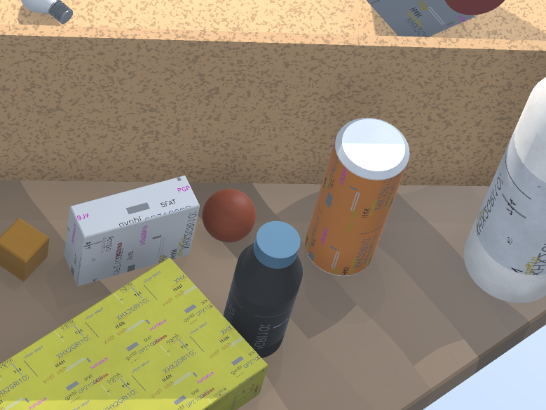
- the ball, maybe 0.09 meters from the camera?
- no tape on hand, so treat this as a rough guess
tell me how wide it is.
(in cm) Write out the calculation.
Depth ≈ 136.8 cm
Edge pixels: (202, 215), (255, 215)
Size in pixels = 255 - 202 = 53 px
Focal length ≈ 1860 px
True size = depth · size in pixels / focal length = 136.8 · 53 / 1860 = 3.9 cm
